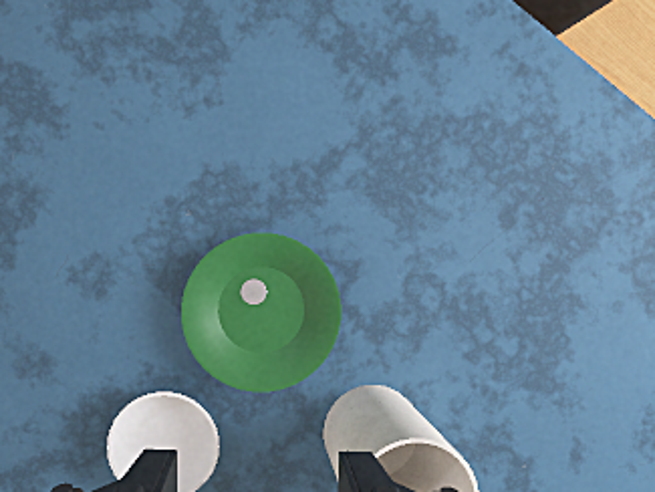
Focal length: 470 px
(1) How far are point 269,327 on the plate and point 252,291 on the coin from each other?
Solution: 3.7 cm
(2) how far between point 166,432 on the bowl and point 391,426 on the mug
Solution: 20.3 cm
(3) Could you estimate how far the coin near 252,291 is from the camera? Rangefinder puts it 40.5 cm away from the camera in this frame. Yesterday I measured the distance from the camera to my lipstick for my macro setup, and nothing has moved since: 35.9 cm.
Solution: 40.5 cm
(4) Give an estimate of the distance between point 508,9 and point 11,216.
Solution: 47.9 cm
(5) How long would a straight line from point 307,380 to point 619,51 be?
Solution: 123.6 cm
